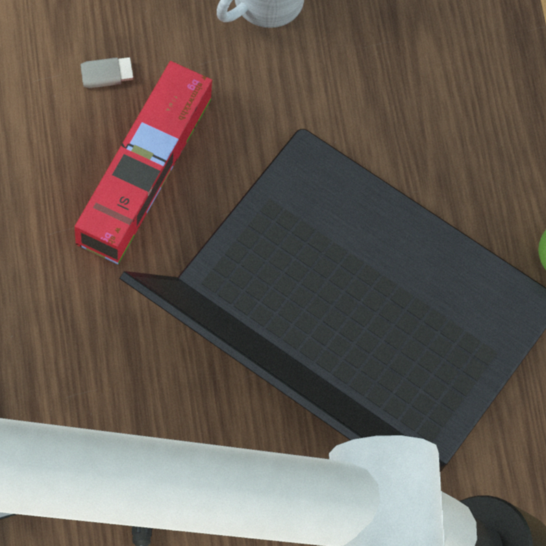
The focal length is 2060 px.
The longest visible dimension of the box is 0.21 meters.
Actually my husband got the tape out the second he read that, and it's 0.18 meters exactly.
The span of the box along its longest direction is 0.18 meters.
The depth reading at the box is 1.72 meters.
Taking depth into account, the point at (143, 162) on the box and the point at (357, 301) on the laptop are 0.21 meters apart.
